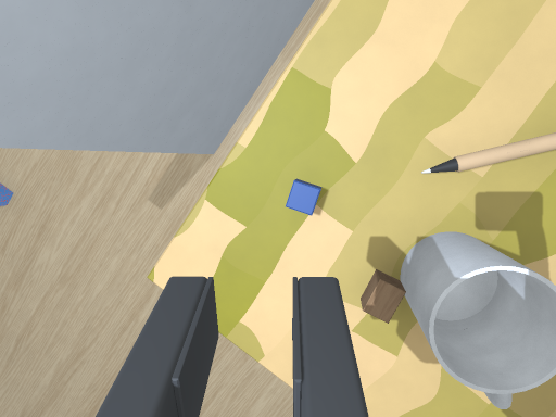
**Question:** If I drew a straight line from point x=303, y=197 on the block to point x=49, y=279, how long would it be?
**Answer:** 57.4 inches

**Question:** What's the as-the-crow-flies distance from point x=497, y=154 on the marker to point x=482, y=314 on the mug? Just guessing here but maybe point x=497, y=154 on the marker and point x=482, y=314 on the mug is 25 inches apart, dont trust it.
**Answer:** 5.7 inches

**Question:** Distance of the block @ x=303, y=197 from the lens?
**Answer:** 12.8 inches

